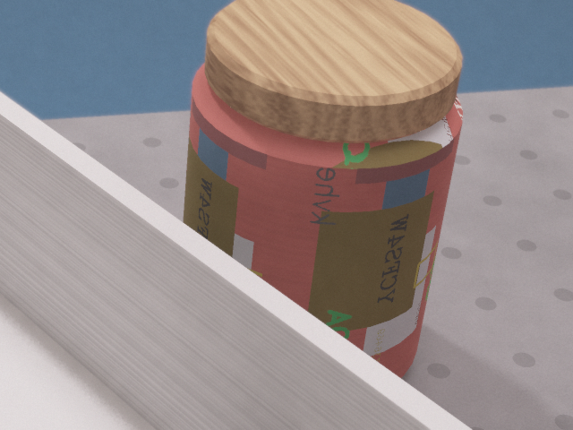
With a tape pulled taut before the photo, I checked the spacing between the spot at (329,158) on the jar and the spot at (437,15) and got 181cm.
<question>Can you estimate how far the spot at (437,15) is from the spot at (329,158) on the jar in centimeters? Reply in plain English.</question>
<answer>The 3D distance between the spot at (329,158) on the jar and the spot at (437,15) comes to 181cm.</answer>
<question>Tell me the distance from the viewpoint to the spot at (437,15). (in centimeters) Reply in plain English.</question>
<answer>Relative to the camera, the spot at (437,15) sits at a depth of 208.4cm.</answer>
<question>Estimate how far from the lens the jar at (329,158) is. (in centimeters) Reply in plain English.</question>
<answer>The range from the camera to the jar at (329,158) is 31.4cm.</answer>
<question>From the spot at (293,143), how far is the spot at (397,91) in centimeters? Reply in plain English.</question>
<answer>A straight line from the spot at (293,143) to the spot at (397,91) would be 2.8cm long.</answer>
